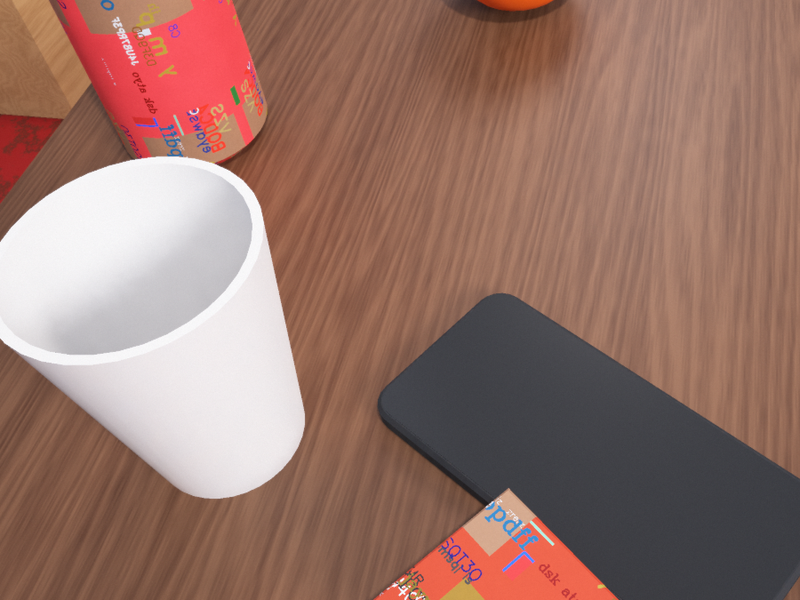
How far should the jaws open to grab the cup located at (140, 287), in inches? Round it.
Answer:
3
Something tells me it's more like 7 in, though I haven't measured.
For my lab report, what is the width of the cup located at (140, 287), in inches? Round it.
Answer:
3
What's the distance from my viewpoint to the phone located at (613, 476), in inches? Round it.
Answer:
11
